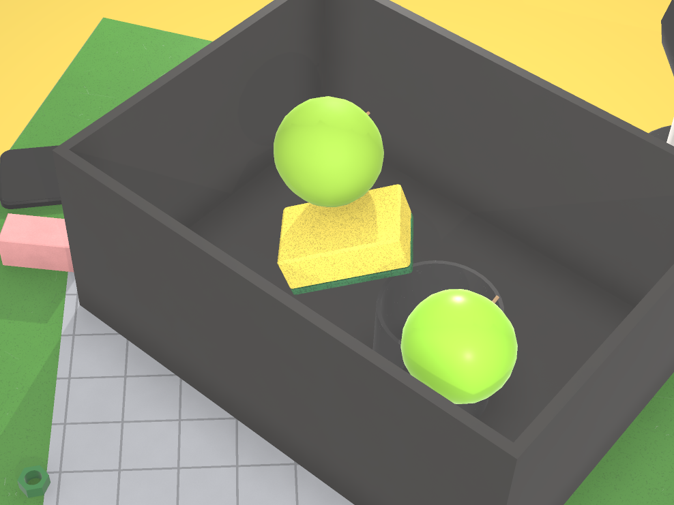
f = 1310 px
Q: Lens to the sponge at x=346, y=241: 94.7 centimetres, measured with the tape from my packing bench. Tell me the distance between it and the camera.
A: The camera is separated from the sponge at x=346, y=241 by 94.7 centimetres.
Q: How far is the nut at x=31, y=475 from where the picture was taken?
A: Relative to the camera, the nut at x=31, y=475 sits at a depth of 94.2 centimetres.
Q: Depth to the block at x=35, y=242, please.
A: The block at x=35, y=242 has a depth from the camera of 106.1 centimetres.
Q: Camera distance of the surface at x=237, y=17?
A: The surface at x=237, y=17 has a depth from the camera of 236.3 centimetres.
